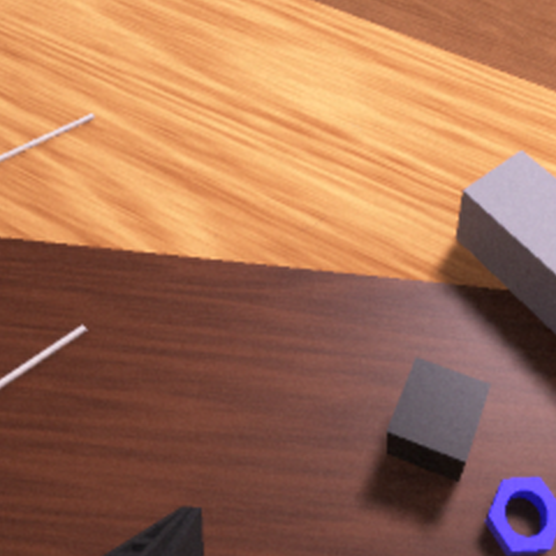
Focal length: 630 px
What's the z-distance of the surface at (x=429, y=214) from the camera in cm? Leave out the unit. 33.3
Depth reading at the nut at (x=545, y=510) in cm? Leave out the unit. 24.3
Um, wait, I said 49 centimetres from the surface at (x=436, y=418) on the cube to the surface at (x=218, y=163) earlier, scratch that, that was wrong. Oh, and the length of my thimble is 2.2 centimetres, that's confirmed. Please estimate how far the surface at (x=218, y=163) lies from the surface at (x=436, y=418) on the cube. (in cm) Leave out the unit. 19.7
